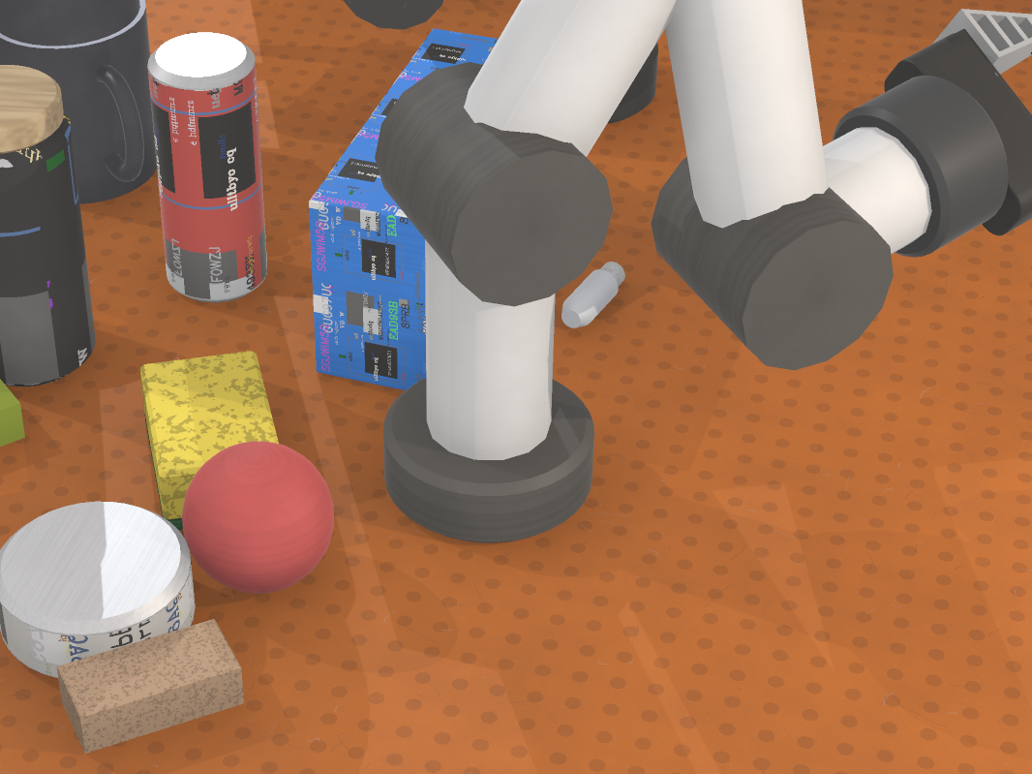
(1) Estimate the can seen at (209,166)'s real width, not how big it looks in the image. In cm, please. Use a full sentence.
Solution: Width-wise, the can seen at (209,166) comes in at 5.3 cm.
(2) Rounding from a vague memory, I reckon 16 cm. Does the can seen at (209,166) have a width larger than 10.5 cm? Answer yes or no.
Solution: no
